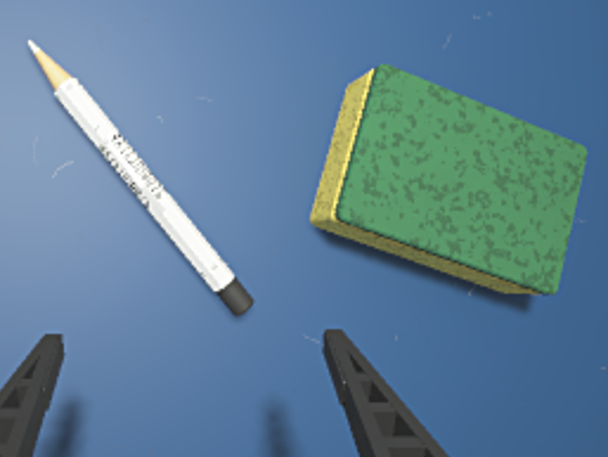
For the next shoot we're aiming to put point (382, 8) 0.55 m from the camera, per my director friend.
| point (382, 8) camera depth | 0.312 m |
